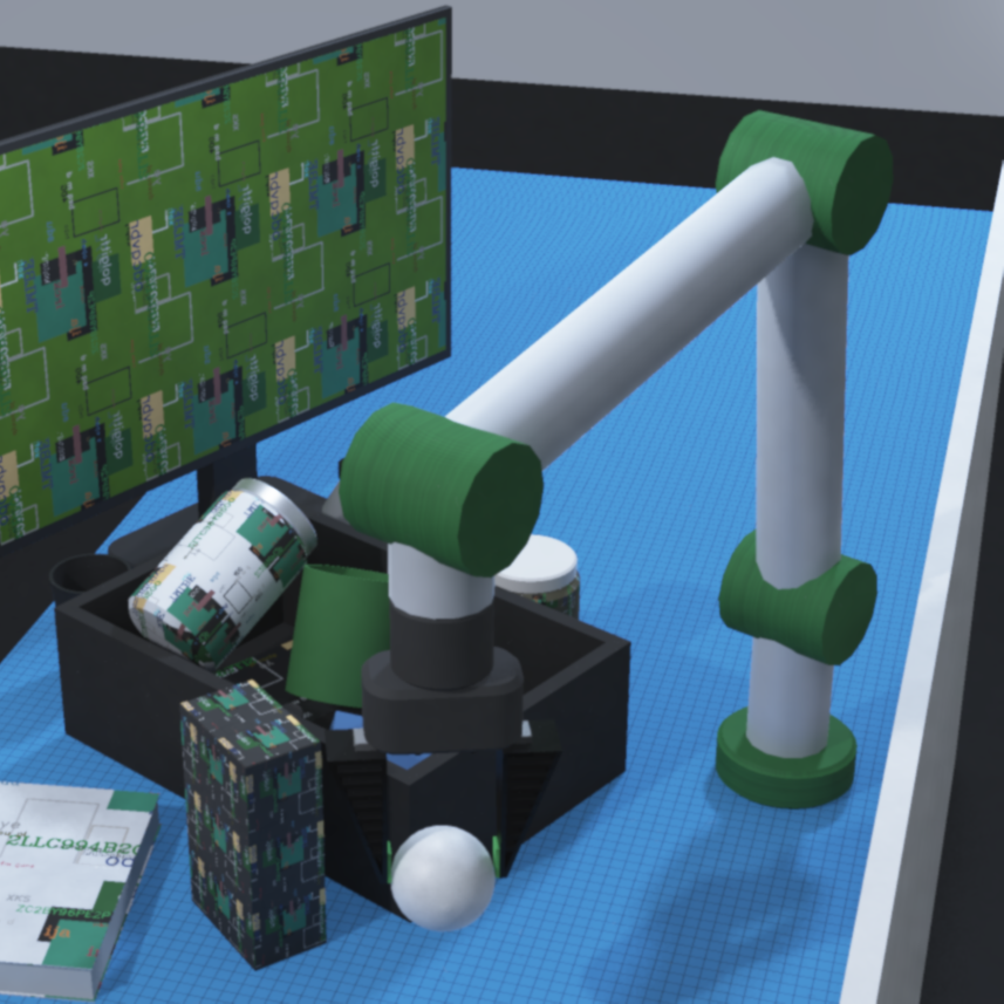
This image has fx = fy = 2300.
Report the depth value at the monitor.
6.7 ft.
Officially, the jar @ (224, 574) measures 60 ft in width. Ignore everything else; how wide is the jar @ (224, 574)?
60 ft can't be right. It looks like about 0.3 ft.
